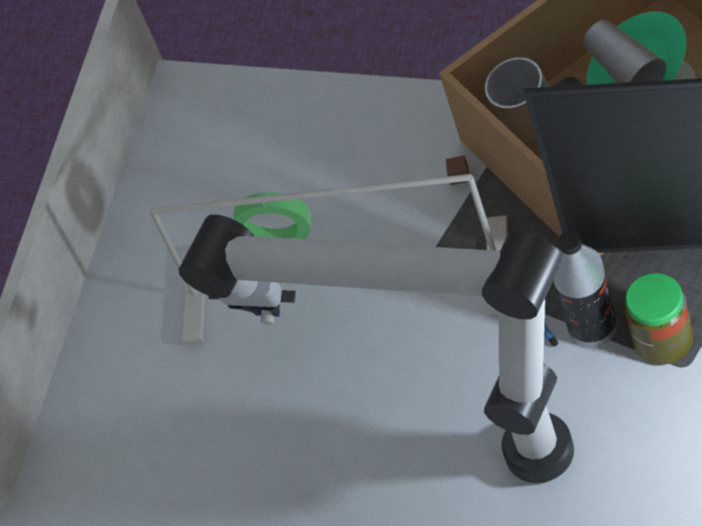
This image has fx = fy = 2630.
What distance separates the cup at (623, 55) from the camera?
12.1 feet.

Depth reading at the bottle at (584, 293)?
11.5 feet.

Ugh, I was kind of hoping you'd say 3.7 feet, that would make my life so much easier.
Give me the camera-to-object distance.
11.5 feet.

